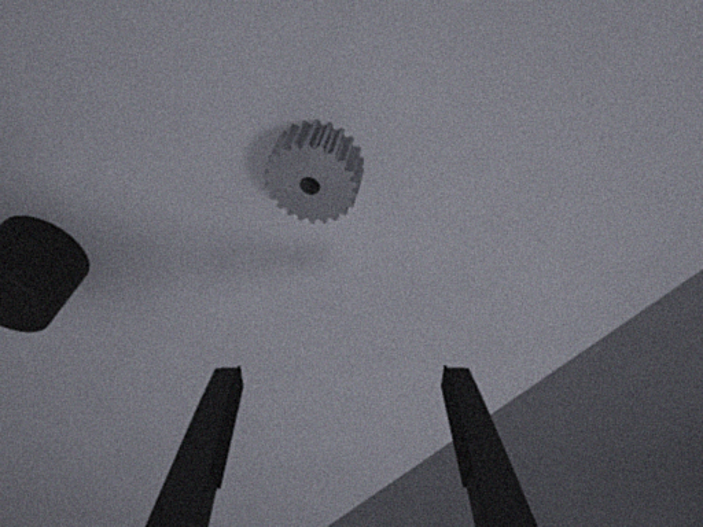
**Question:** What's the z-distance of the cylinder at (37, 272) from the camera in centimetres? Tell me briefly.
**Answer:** Approximately 24.1 cm.

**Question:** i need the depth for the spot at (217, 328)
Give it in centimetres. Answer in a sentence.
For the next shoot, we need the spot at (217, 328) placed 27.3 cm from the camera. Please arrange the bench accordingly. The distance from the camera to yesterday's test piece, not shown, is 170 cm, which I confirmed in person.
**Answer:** Its depth is about 29.8 cm.

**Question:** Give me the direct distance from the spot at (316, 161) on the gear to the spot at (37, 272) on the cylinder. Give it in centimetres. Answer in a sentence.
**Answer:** That's roughly 15.4 cm.

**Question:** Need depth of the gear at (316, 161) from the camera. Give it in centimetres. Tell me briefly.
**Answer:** Somewhere near 18.4 cm.

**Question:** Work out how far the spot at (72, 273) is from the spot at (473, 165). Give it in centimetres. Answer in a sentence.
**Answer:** They're about 20.6 cm apart.

